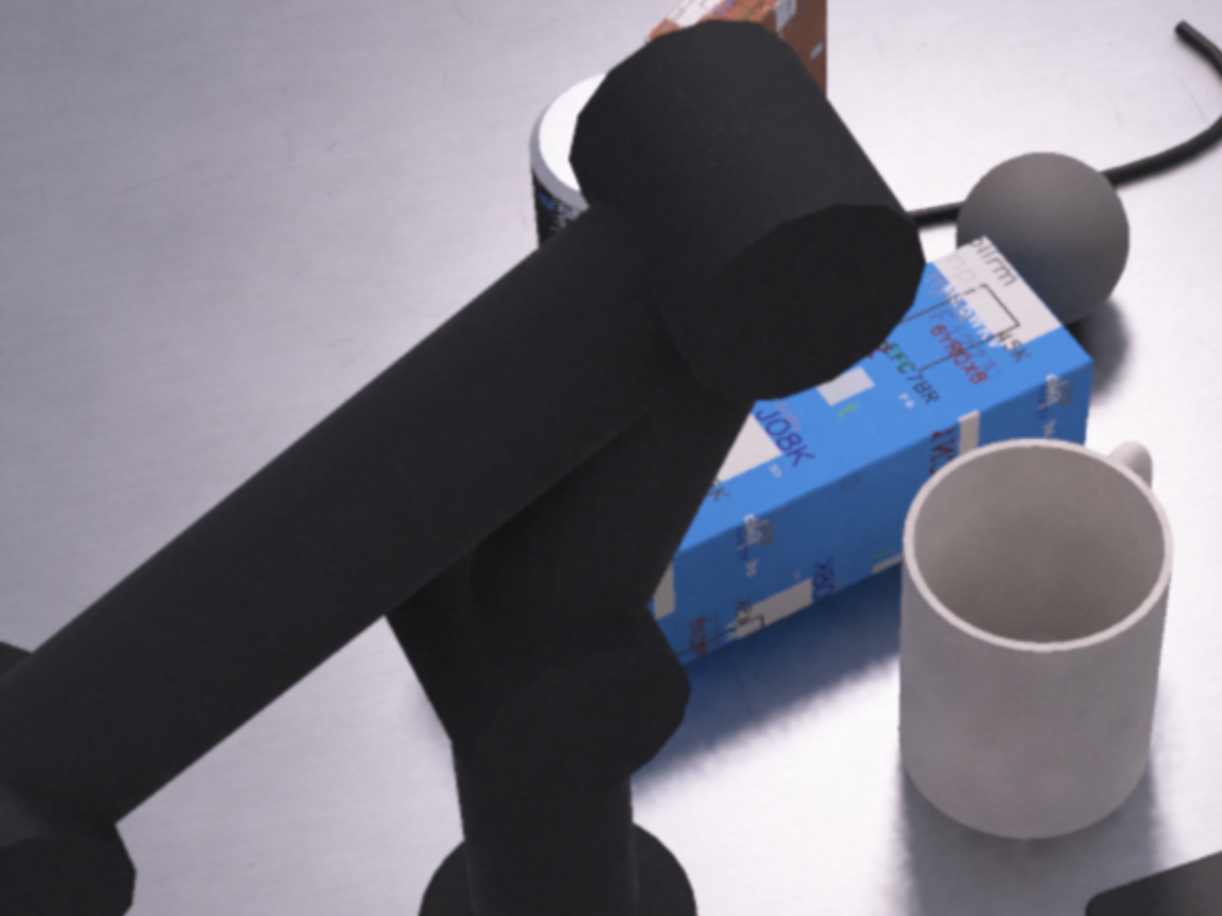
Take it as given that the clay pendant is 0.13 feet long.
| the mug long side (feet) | 0.5 |
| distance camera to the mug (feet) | 4.2 |
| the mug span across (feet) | 0.3 |
